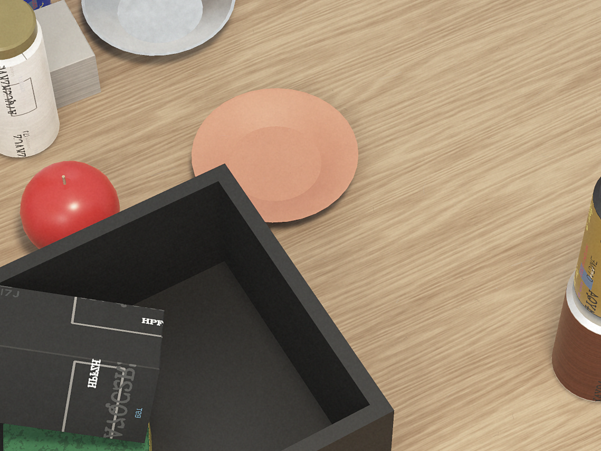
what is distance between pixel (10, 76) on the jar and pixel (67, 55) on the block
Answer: 0.1 m.
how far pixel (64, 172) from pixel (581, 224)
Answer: 0.45 m.
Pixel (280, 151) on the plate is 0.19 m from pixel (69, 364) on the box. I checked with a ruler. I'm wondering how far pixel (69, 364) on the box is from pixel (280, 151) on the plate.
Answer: 0.19 m.
